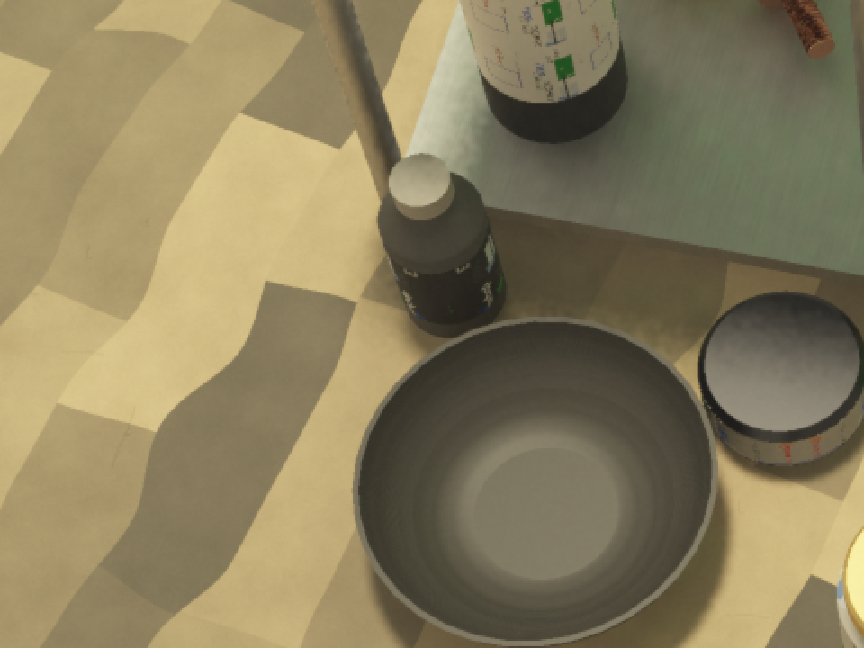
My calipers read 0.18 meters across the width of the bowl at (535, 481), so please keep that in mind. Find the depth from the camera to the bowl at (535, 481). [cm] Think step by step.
Physical size = 18.0 cm (as stated)
Edges: (353, 482), (717, 482)
Size in pixels = 717 - 353 = 364 px
Focal length: about 3280 px
Distance from the camera = focal length * physical size / size in pixels = 3280 * 18.0 / 364 = 162.2 cm
